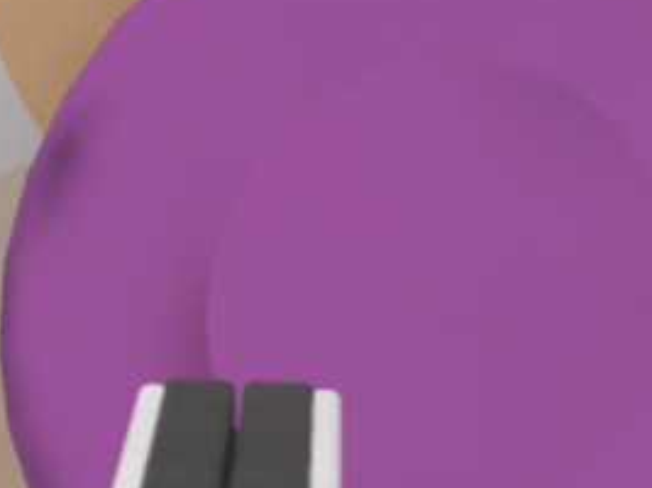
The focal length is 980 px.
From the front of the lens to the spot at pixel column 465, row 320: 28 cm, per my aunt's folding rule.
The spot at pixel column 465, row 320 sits 28 cm from the camera.
